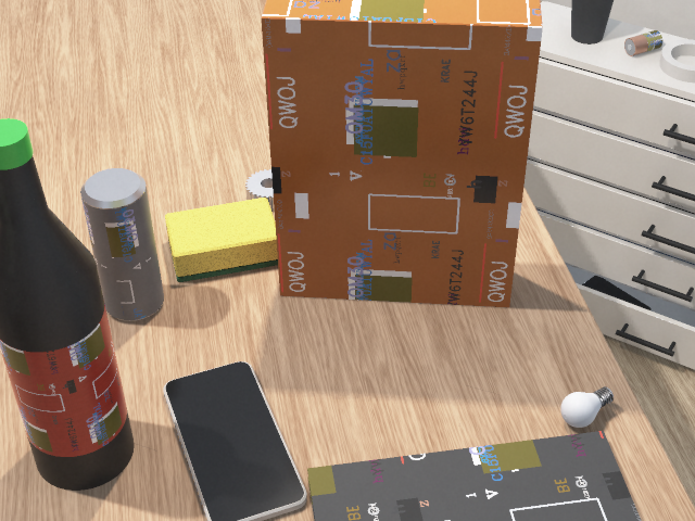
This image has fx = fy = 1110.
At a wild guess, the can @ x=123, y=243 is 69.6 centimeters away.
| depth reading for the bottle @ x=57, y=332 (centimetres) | 73.1 |
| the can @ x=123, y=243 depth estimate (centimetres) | 91.2 |
